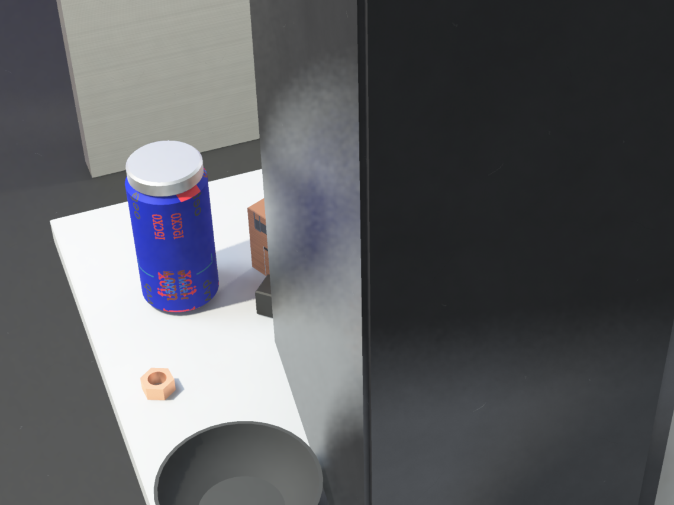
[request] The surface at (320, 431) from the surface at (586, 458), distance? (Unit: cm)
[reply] 21.3
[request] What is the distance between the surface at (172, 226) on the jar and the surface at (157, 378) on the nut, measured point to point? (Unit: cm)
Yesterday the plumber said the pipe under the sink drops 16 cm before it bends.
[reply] 13.2
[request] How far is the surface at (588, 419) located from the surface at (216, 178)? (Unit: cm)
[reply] 191.5
